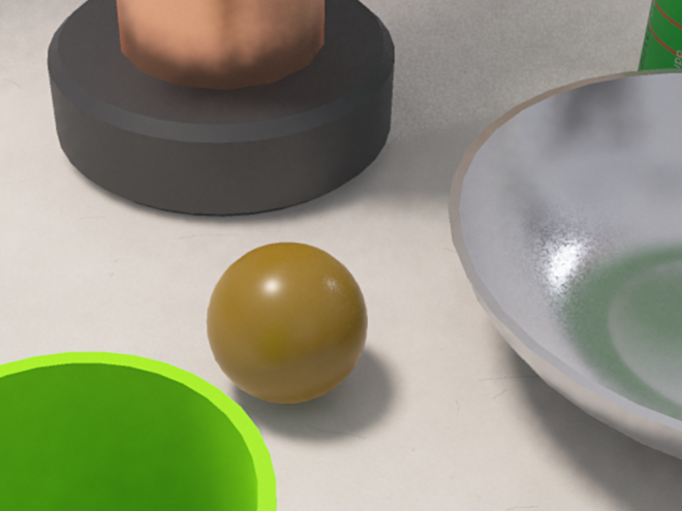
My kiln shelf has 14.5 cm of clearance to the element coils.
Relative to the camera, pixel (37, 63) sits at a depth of 48 cm.
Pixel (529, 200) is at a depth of 38.3 cm.
